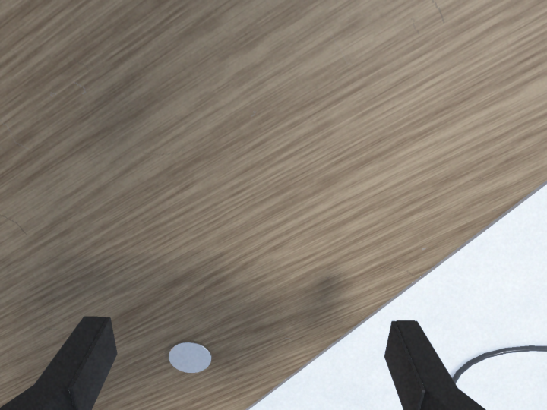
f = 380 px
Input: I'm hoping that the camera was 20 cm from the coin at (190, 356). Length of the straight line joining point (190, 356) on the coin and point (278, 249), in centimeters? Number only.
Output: 8.8
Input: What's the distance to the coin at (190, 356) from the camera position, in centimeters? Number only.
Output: 22
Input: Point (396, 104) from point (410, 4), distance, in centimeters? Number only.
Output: 3.7
